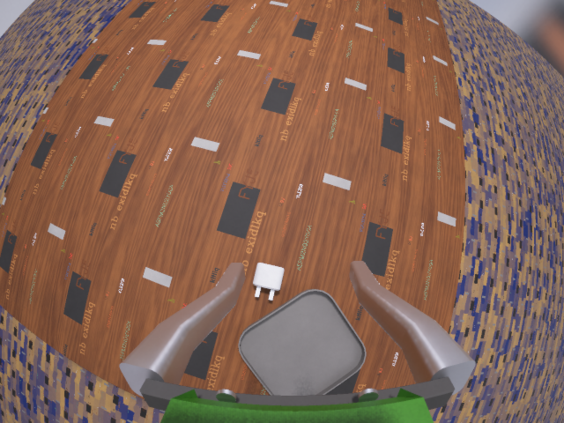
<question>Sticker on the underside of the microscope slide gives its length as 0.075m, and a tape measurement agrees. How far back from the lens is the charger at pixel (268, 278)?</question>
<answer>0.4m.</answer>
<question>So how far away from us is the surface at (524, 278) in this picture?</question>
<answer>1.38m.</answer>
